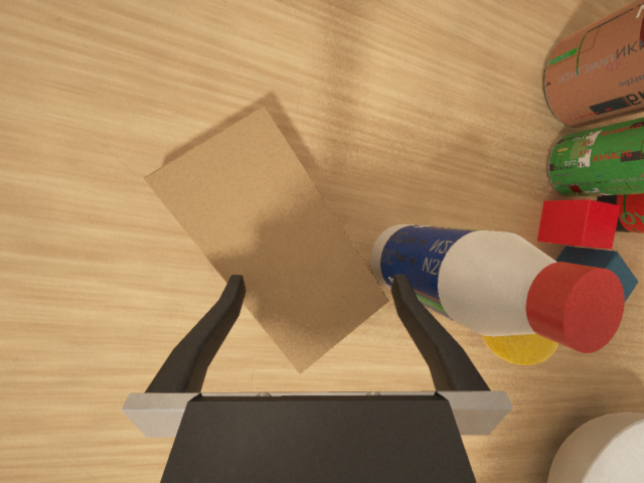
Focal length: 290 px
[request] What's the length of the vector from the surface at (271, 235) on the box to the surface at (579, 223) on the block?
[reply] Looks like 23.4 cm.
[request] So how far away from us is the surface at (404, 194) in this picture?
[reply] 21.4 cm.
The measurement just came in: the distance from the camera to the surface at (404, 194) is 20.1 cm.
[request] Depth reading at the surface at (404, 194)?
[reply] From what you told me, 20.1 cm.
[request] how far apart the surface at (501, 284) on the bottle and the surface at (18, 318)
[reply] It comes to 22.4 cm.
